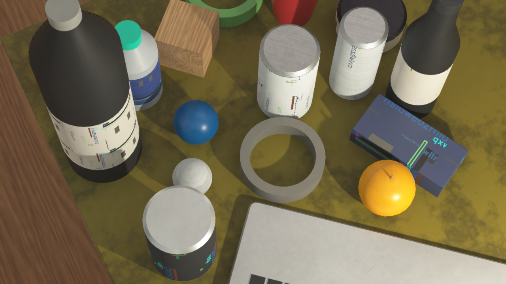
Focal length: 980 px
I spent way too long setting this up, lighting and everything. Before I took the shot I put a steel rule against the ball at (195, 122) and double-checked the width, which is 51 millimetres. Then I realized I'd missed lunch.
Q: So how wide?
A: 51 millimetres
